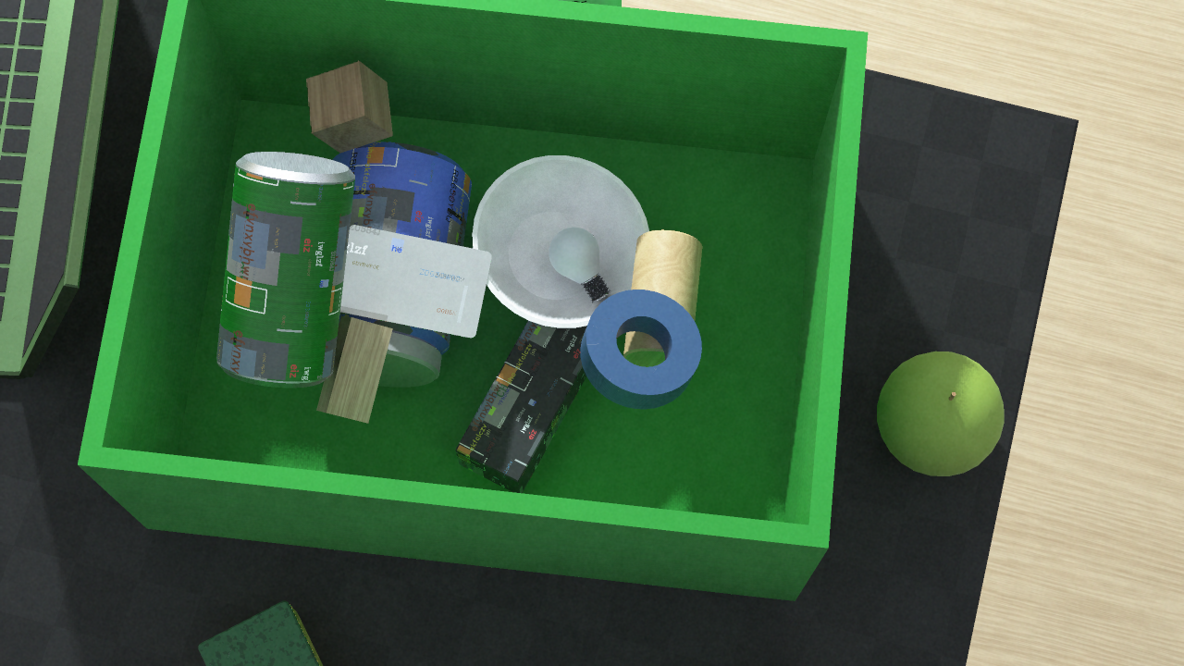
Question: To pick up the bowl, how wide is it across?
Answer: 102 mm.

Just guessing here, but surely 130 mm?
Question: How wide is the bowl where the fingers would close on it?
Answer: 102 mm.

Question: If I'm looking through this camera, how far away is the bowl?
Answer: 1192 mm.

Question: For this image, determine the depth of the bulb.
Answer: 1154 mm.

